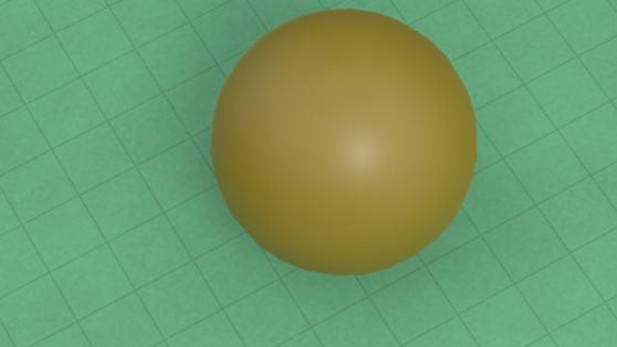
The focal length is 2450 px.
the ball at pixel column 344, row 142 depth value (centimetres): 35
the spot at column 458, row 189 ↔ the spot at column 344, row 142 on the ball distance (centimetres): 2
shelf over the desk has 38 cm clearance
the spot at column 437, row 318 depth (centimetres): 37
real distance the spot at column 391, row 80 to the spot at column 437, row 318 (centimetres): 4
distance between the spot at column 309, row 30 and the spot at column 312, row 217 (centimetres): 3
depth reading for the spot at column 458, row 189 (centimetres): 36
